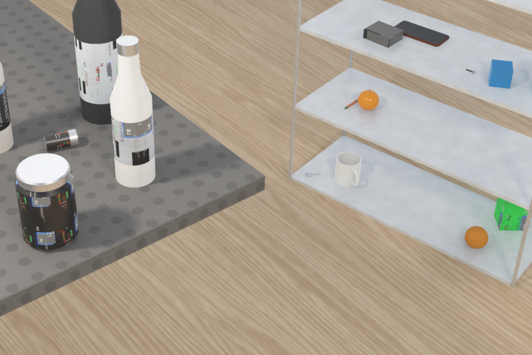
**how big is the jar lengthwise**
12.9 centimetres.

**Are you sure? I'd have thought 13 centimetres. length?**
12.9 centimetres.

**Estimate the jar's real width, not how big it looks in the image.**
7.4 centimetres.

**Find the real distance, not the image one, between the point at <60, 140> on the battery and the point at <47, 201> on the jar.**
25.1 centimetres.

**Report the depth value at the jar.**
118.6 centimetres.

